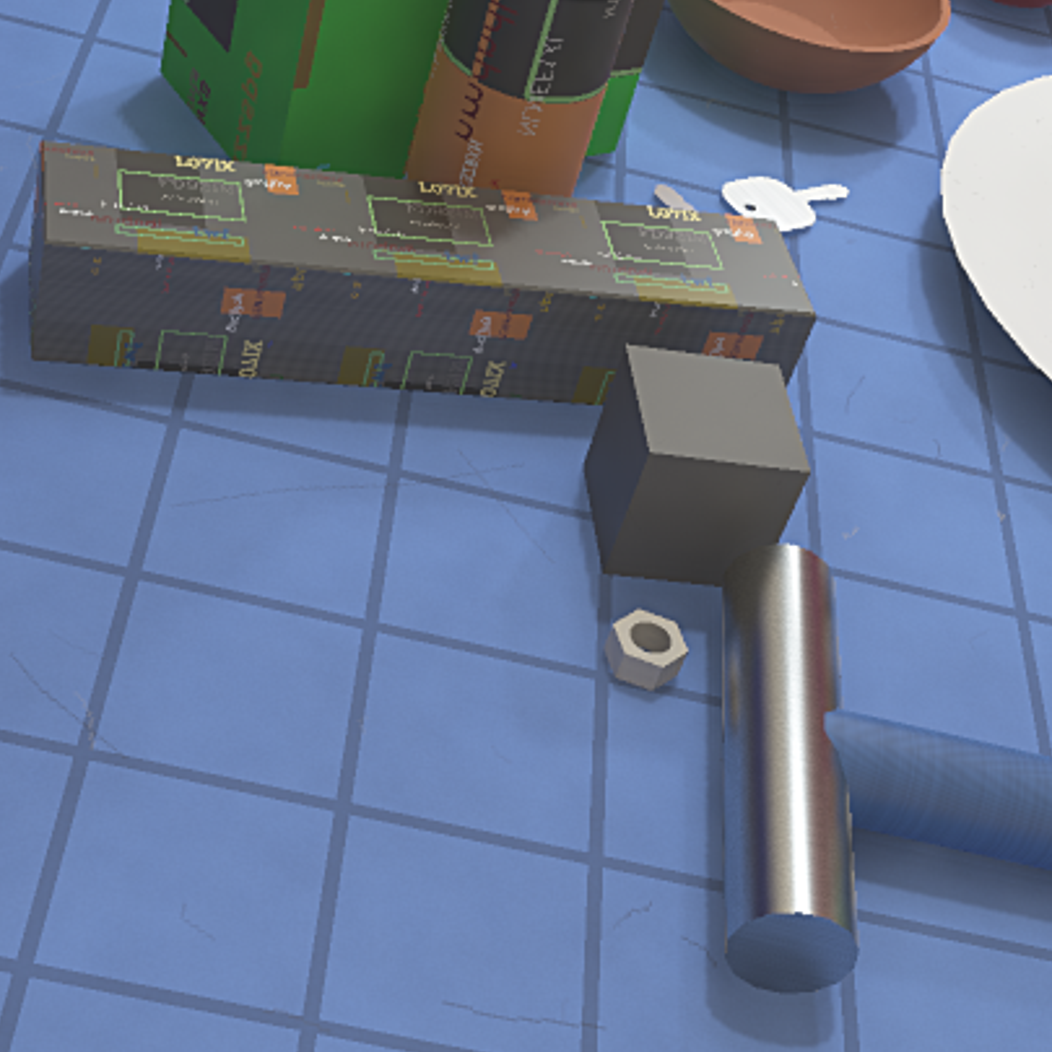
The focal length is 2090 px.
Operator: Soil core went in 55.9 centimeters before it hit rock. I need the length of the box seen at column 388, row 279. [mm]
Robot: 201 mm or so.
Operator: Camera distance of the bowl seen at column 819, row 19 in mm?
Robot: Estimated at 735 mm.
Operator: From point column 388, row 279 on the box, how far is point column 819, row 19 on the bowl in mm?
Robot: My estimate is 292 mm.
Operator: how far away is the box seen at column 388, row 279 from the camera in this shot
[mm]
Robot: 515 mm from the camera.
